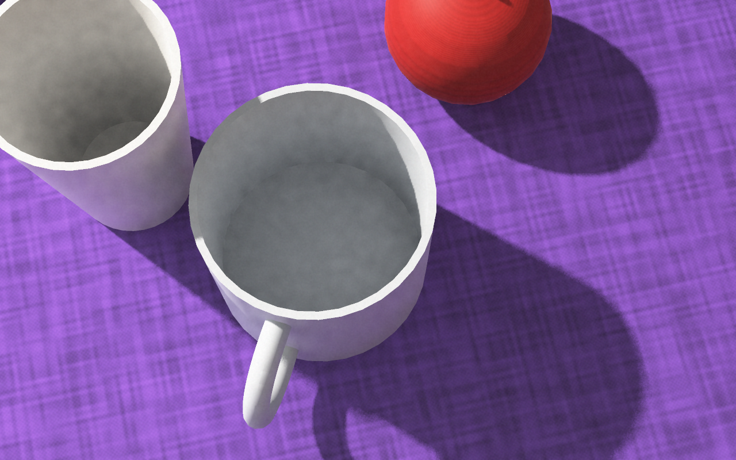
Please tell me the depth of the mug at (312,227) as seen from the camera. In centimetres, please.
Estimated at 52.6cm.
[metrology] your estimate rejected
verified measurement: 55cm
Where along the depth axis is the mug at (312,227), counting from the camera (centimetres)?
The depth is 55cm.
